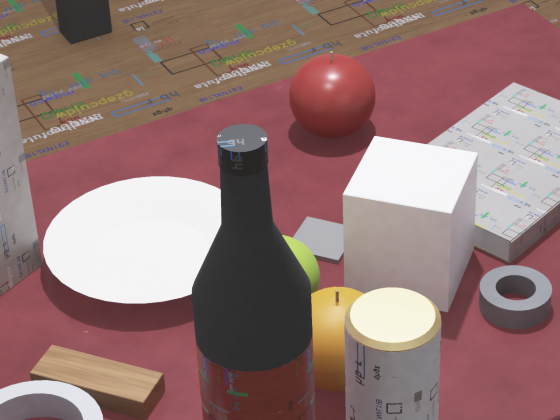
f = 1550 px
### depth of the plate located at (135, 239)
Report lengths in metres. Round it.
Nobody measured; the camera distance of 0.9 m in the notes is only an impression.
1.33

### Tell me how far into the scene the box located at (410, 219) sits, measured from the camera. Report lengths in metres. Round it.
1.2

